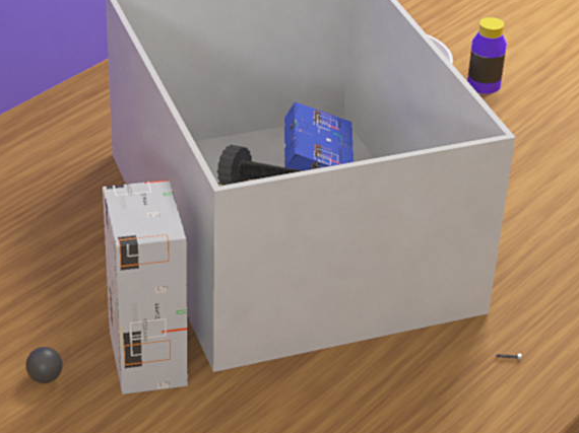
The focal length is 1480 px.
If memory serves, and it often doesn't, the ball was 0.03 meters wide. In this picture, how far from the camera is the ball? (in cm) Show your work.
Actual size ≈ 3.5 cm
Endpoints: (25, 365), (62, 365)
Apparent size = 62 - 25 = 37 px
Distance from the camera = focal length · actual size / apparent size = 1480 · 3.5 / 37 = 140.0 cm
